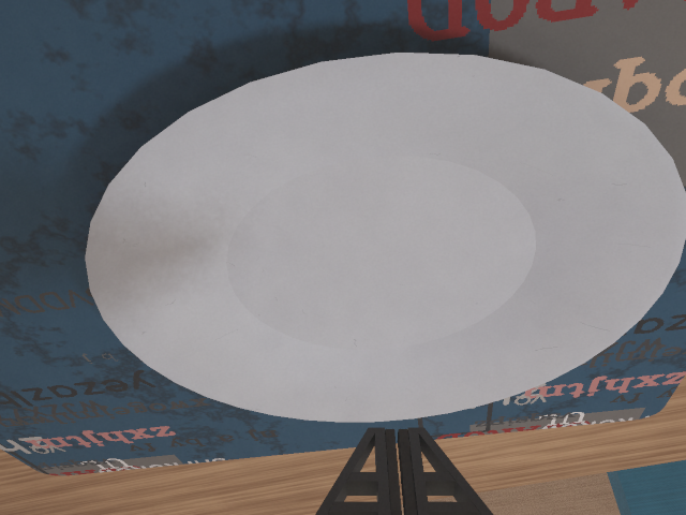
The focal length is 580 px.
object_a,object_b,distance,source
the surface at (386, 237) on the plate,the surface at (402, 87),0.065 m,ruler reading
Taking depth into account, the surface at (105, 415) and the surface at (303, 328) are 0.129 m apart.
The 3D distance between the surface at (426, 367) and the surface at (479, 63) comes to 0.149 m.
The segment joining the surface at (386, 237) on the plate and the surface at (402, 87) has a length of 0.065 m.
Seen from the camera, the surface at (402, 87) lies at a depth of 0.129 m.
